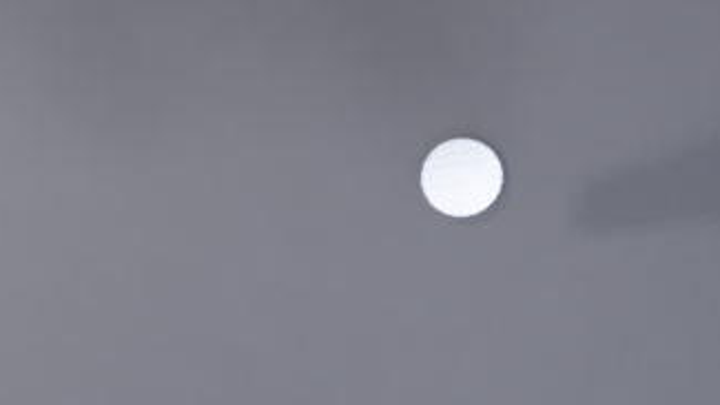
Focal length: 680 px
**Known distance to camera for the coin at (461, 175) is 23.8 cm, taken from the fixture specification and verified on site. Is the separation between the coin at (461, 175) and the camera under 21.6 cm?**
no

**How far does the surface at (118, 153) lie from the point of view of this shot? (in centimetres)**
24.5

